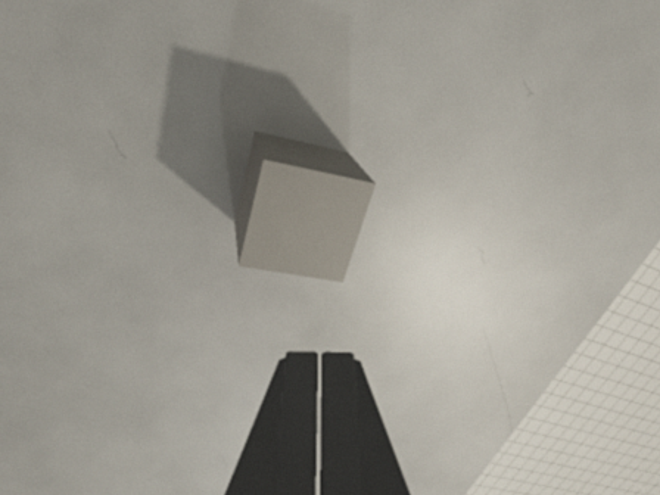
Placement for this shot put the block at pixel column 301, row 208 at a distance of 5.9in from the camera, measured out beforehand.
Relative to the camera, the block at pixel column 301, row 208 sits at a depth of 5.9in.
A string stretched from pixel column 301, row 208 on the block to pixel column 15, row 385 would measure 5.6in.
